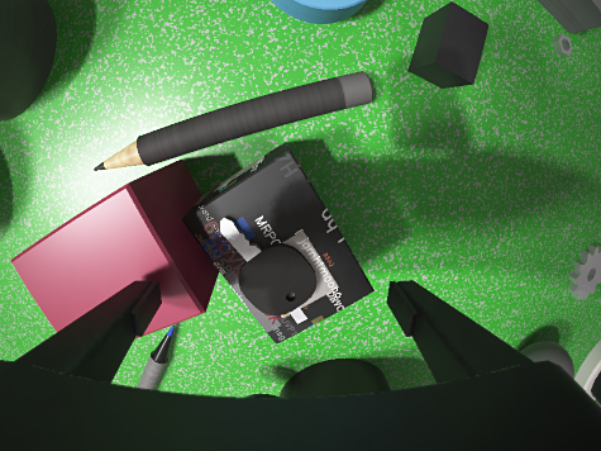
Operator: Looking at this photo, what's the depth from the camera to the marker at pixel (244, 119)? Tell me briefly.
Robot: The marker at pixel (244, 119) sits 0.14m from the camera.
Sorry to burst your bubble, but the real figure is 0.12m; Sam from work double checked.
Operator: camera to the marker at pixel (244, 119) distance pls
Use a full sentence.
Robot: The marker at pixel (244, 119) has a depth from the camera of 0.12m.
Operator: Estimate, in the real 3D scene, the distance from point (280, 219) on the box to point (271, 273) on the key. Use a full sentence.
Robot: From point (280, 219) on the box to point (271, 273) on the key it is 0.018m.
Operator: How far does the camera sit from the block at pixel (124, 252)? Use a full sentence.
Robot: The distance from the camera to the block at pixel (124, 252) is 0.085m.
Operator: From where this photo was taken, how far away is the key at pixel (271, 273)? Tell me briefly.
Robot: The depth of the key at pixel (271, 273) is 0.108m.
